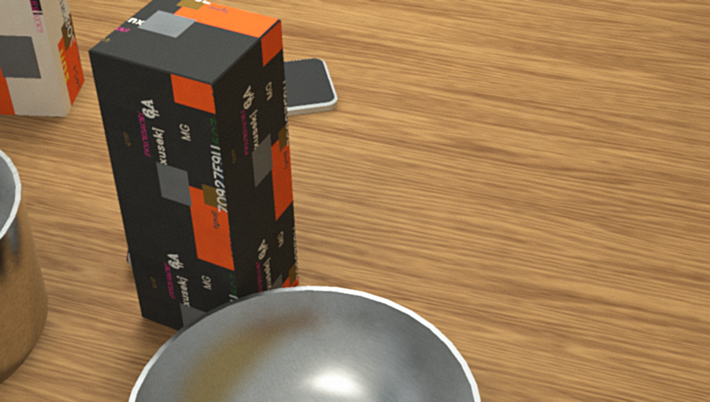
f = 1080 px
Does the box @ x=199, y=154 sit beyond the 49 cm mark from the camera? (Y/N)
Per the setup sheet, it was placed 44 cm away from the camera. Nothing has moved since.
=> N
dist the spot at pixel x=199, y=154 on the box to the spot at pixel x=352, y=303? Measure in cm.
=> 10 cm
